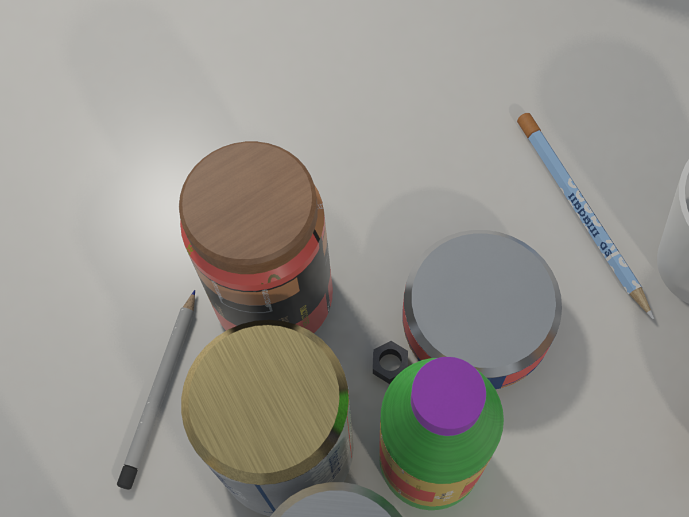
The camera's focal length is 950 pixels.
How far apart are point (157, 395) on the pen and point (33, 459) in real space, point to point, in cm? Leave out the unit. 7.5
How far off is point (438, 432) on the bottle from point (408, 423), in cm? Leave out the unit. 1.9
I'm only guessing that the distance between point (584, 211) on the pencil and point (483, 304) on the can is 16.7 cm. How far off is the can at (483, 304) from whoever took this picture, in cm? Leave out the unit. 50.5
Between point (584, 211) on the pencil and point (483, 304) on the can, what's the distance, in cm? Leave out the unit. 9.7
